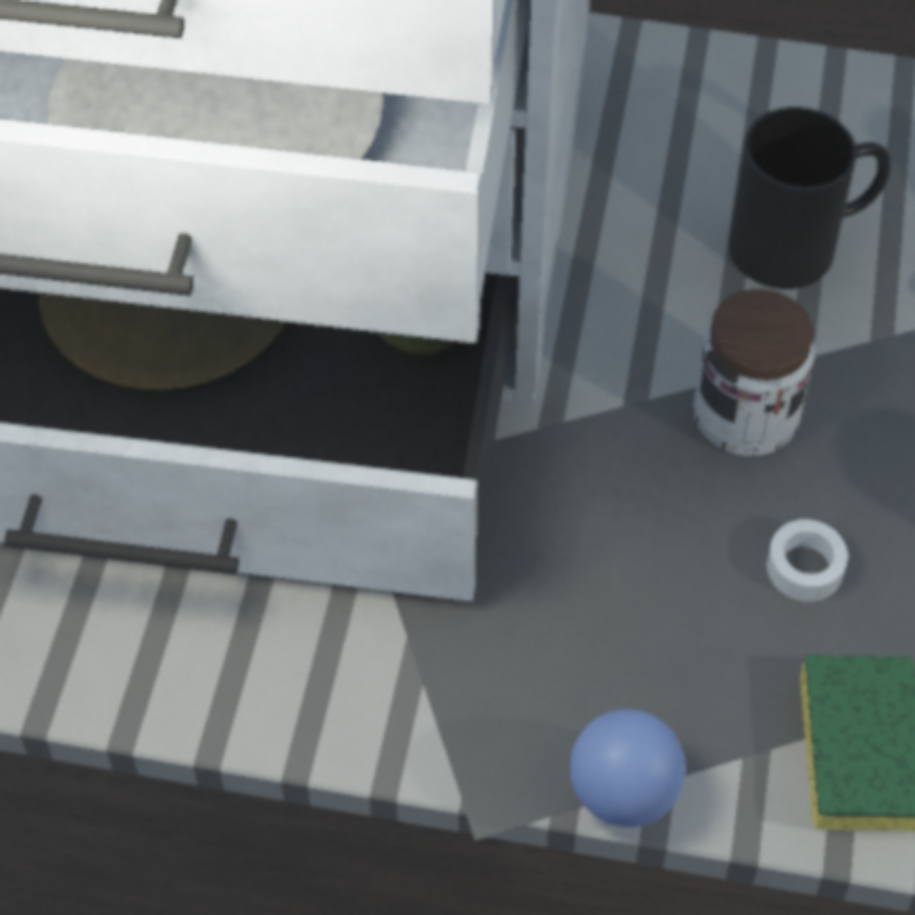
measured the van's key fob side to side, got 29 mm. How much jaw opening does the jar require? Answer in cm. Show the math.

Depth ≈ 133.5 cm
Edge pixels: (701, 361), (808, 382)
Span in pixels = √((808 − 701)² + (382 − 361)²) = 109 px
Focal length ≈ 2100 px
Real span = depth × span in pixels / focal length = 133.5 × 109 / 2100 = 6.9 cm
